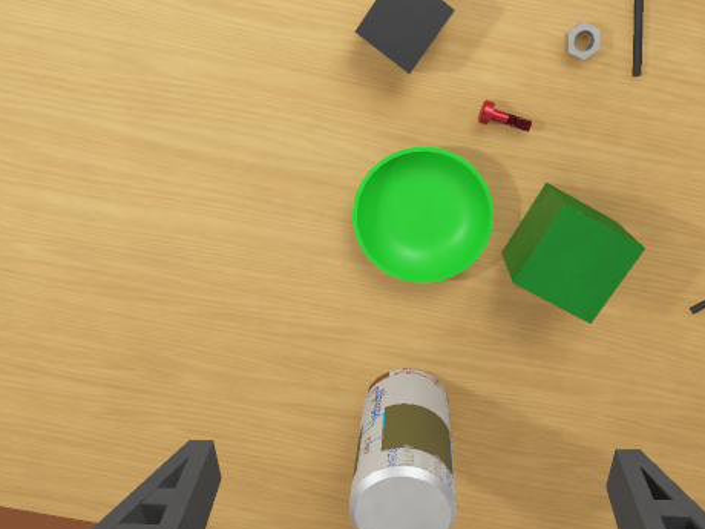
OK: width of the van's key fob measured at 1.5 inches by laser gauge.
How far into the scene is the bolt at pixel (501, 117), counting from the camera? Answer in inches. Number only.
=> 15.3
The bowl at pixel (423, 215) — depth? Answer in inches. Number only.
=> 16.7
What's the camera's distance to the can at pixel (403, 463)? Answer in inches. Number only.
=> 14.3
